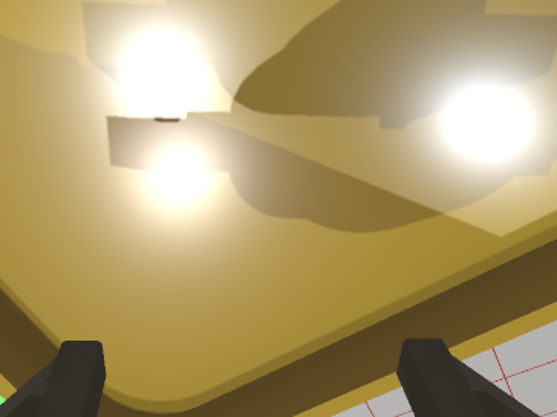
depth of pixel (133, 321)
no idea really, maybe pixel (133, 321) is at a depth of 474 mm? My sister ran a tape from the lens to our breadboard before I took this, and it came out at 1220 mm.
Depth: 216 mm.

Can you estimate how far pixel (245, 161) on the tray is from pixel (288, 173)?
roughly 16 mm

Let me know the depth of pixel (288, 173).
193 mm.

